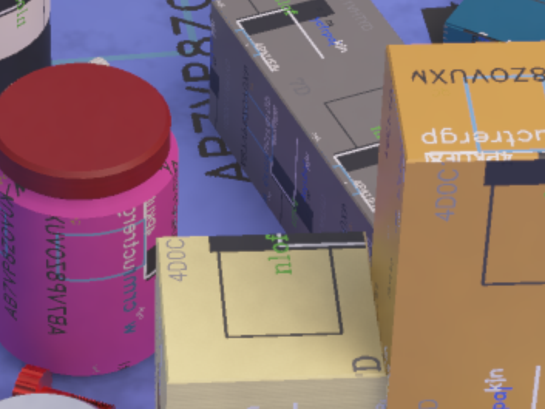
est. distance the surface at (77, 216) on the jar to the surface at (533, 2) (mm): 330
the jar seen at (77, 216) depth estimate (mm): 1213
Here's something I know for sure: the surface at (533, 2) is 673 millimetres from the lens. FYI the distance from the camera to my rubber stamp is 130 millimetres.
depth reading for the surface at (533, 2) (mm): 673
